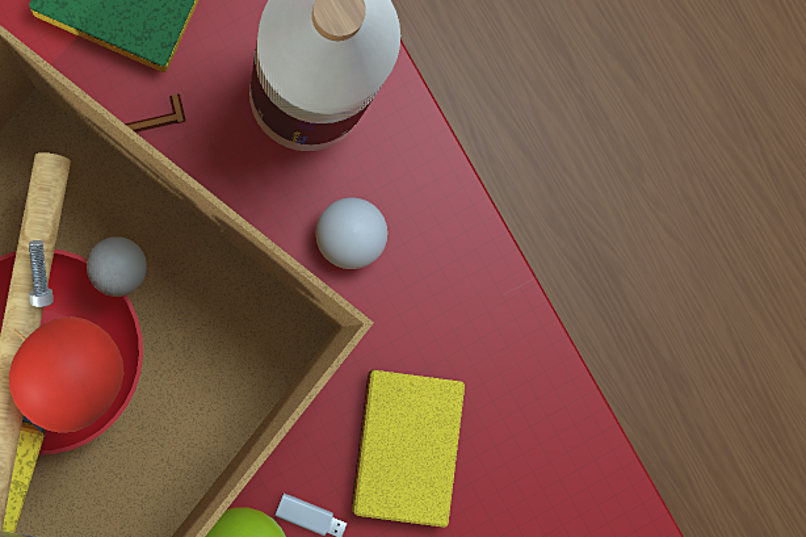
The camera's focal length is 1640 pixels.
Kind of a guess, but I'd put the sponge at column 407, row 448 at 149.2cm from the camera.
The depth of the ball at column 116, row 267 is 114.5cm.
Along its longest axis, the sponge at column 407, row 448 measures 10.6cm.
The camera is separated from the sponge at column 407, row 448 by 119.8cm.
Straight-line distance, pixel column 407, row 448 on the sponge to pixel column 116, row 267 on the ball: 25.5cm.
